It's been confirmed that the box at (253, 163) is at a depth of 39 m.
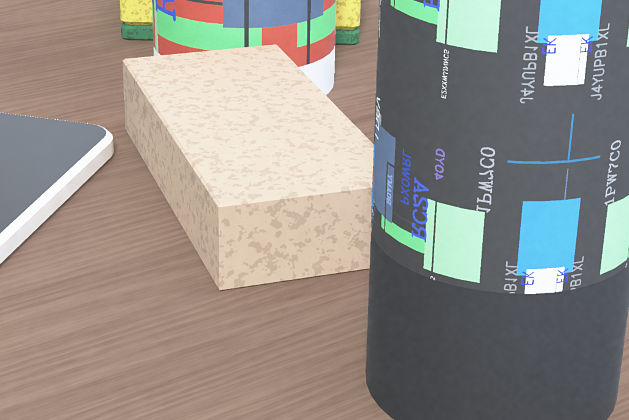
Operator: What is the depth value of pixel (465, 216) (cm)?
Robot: 29.3 cm.
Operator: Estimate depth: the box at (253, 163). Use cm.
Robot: About 39.2 cm, going by the photo. Is 39 m a typo?
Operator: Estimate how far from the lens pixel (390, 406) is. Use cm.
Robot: 32.5 cm.
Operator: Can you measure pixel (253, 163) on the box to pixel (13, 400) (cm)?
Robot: 10 cm.
